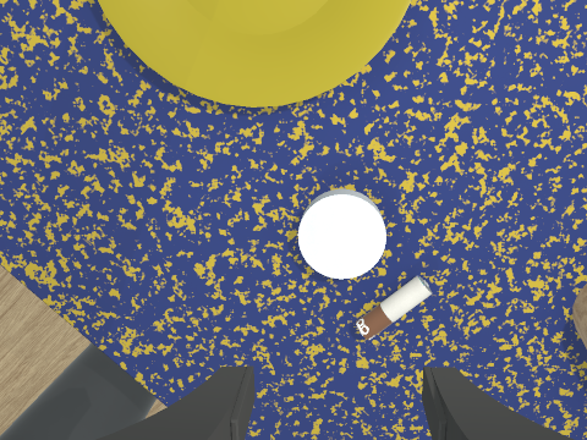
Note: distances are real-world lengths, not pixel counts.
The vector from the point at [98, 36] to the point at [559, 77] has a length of 26 cm.
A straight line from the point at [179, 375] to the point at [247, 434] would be 6 cm long.
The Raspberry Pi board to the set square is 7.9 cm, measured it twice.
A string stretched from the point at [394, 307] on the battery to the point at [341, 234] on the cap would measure 6 cm.
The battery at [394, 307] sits 31 cm from the camera.
